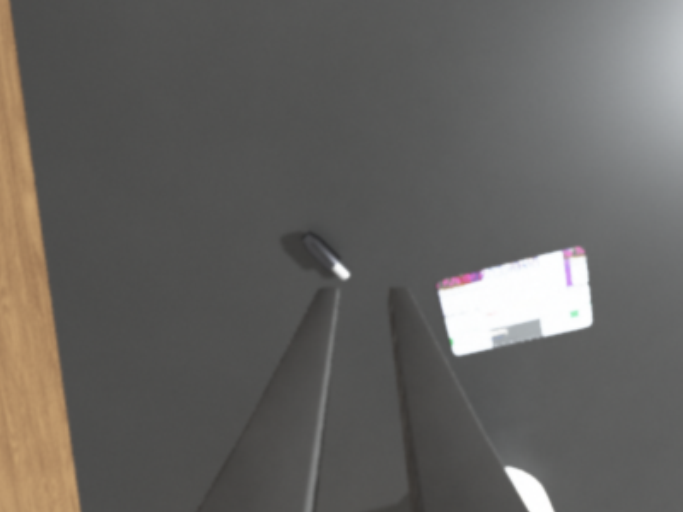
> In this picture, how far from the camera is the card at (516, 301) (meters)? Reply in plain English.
That's 0.253 metres.
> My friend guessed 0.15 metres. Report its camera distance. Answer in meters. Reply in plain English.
Maybe 0.253 metres.
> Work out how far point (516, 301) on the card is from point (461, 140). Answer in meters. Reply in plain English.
Just about 0.103 metres.
